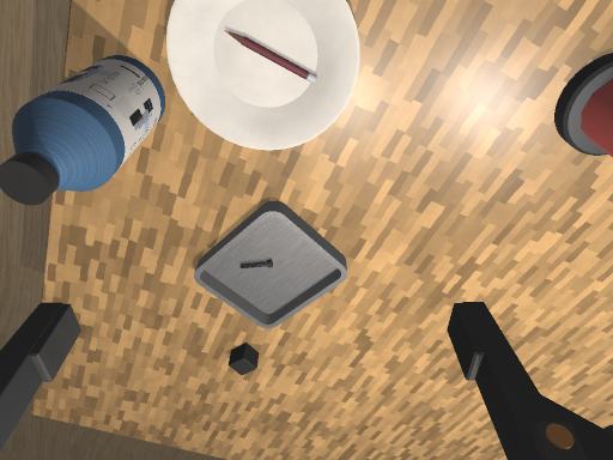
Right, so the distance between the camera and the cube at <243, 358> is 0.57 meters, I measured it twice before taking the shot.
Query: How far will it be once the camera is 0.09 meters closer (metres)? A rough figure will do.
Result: 0.48 meters
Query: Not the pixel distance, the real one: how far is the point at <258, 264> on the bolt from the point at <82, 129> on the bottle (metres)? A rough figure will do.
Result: 0.26 meters
